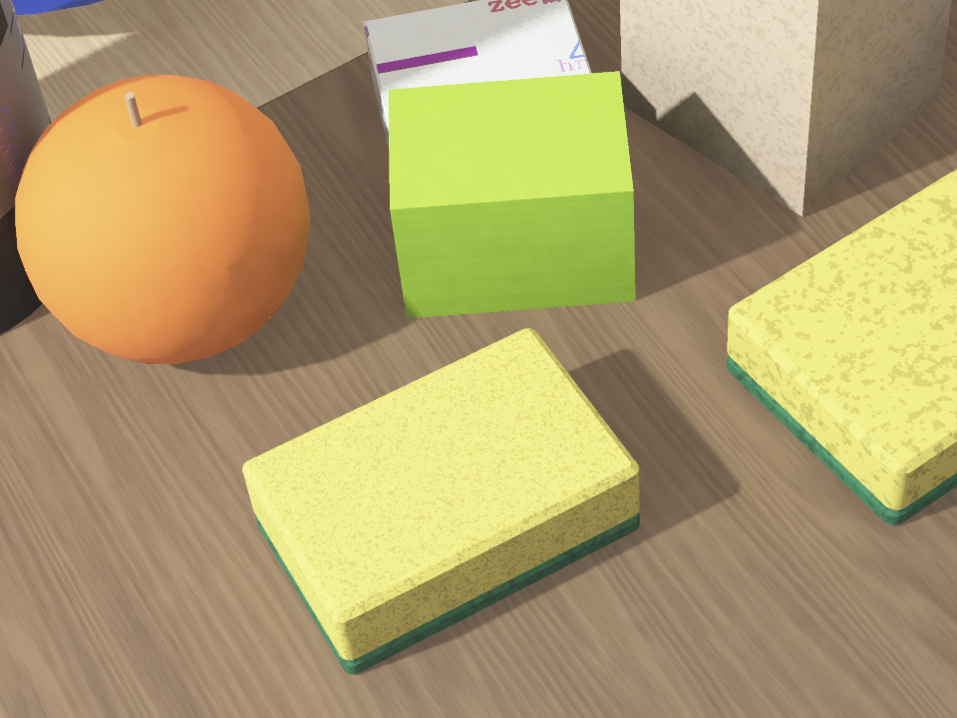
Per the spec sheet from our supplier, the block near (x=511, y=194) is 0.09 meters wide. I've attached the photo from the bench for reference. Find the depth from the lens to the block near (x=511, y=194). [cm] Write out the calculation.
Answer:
Real span ≈ 9.0 cm (as stated)
Edge pixels: (389, 204), (632, 185)
Span in the image = √((632 - 389)² + (204 - 185)²) = 244 px
Focal length ≈ 2070 px
Distance from the camera = focal length · real span / span in the image = 2070 · 9.0 / 244 = 76.4 cm
